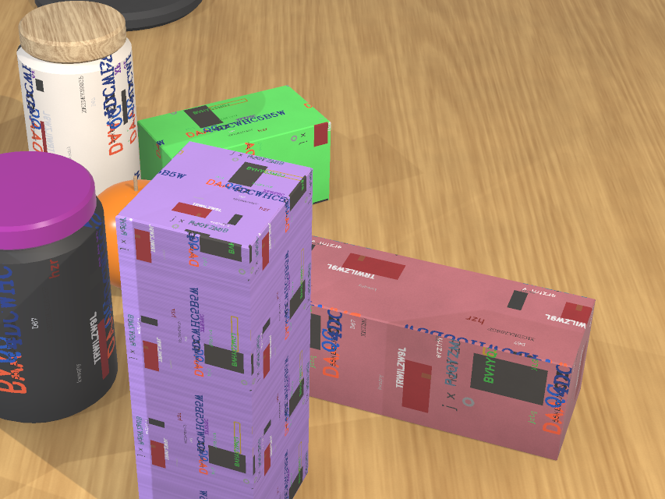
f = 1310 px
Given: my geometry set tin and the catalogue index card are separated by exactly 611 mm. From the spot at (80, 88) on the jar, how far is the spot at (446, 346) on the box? Straight line: 297 mm.
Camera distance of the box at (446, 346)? 726 mm or so.
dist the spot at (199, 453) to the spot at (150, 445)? 27 mm
